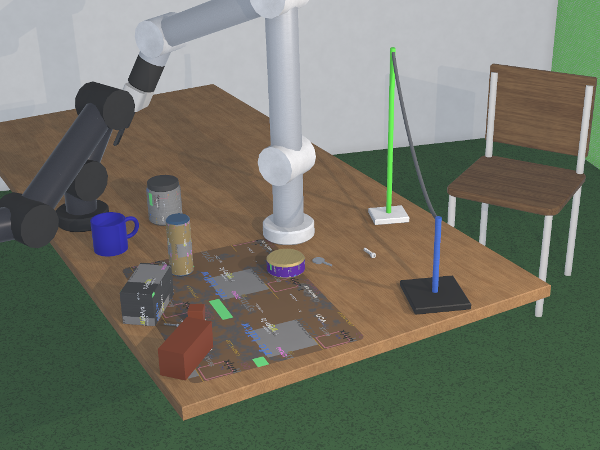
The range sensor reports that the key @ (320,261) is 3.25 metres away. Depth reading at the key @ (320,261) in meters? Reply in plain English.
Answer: 3.25 metres, going by the figure you gave.
